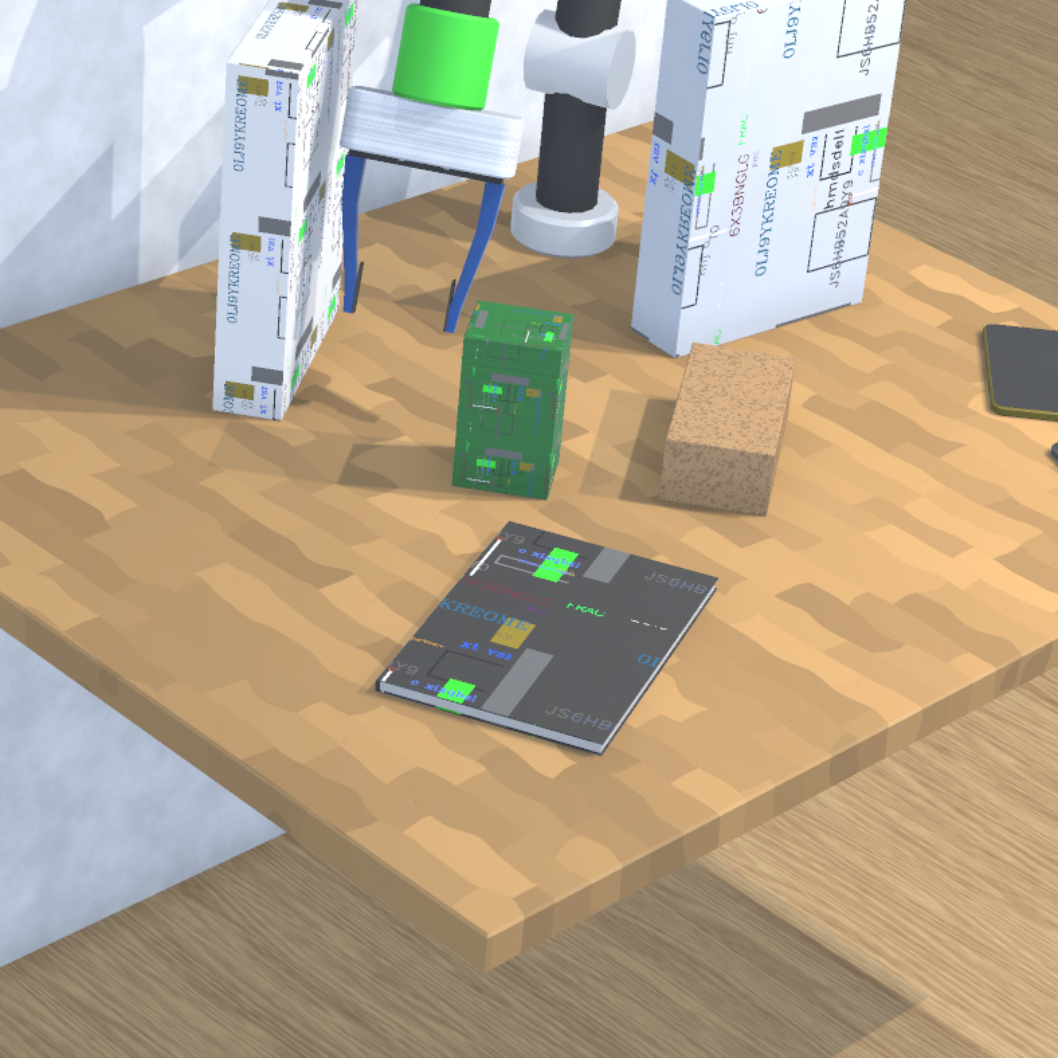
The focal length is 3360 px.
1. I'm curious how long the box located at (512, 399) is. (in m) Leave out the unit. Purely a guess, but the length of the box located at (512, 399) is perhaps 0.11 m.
0.14
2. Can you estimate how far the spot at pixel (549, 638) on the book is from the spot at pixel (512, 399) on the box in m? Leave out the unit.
0.22
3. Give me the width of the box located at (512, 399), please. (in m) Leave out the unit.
0.08
